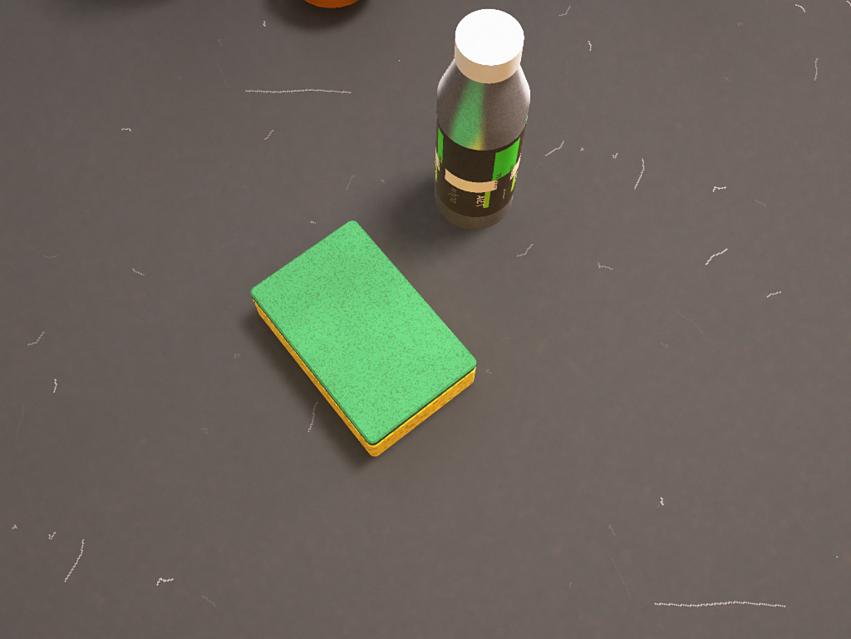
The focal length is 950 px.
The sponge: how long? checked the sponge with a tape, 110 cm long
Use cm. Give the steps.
110 cm can't be right, so I'll go by the picture.
Distance ≈ 48.9 cm
Edges: (302, 254), (429, 415)
Apparent size = sqrt((429 - 302)^2 + (415 - 254)^2) = 205 px
Actual size = distance * apparent size / focal length = 48.9 * 205 / 950 = 10.6 cm
